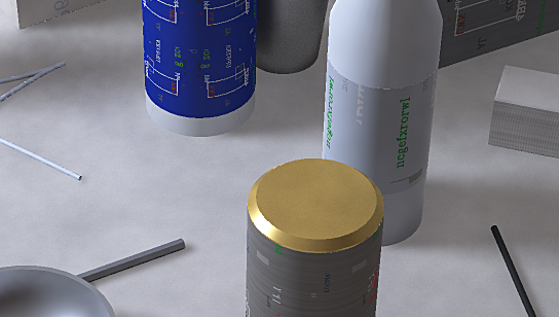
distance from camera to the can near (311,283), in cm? around 78 cm
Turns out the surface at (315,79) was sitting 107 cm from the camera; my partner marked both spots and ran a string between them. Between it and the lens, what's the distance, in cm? 107 cm
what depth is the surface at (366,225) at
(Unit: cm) around 79 cm
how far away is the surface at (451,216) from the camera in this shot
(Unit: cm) around 97 cm
